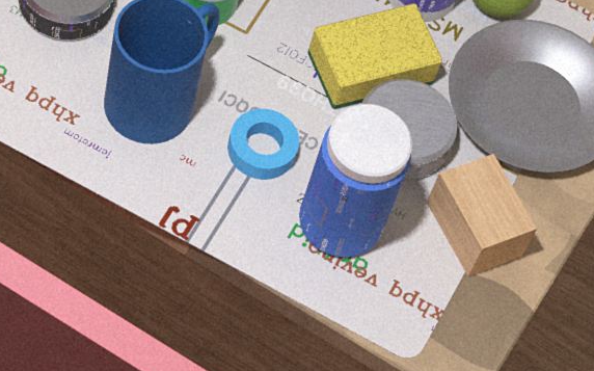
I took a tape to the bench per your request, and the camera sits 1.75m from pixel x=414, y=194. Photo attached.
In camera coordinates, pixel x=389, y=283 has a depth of 1.7m.
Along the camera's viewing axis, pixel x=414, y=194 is 1.75m out.
